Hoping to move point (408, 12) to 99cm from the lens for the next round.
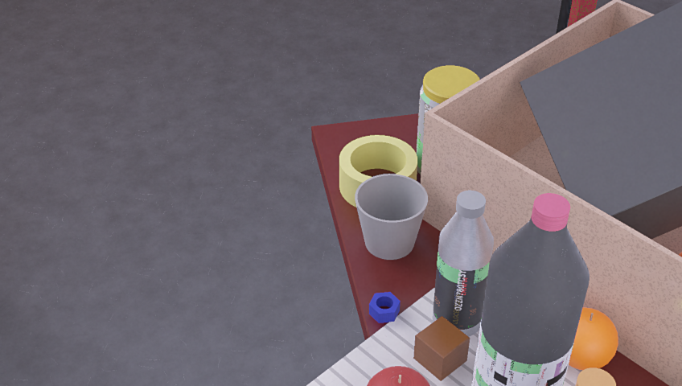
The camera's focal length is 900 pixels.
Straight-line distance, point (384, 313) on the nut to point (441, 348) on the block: 10cm.
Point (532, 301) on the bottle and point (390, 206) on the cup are 42cm apart.
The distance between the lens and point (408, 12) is 308cm.
